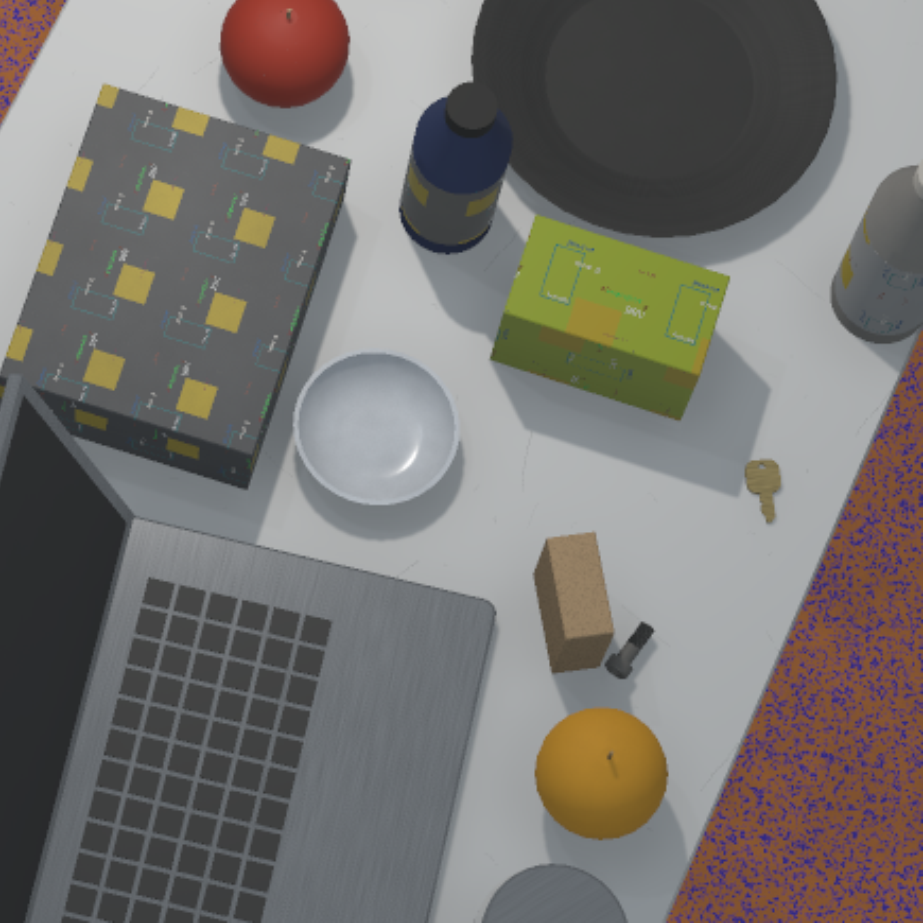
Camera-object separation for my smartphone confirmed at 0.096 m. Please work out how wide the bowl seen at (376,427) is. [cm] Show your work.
Depth ≈ 252.6 cm
Edge pixels: (293, 426), (459, 426)
Span in the image = 459 − 293 = 166 px
Focal length ≈ 4230 px
True span = depth × span in the image / focal length = 252.6 × 166 / 4230 = 9.9 cm
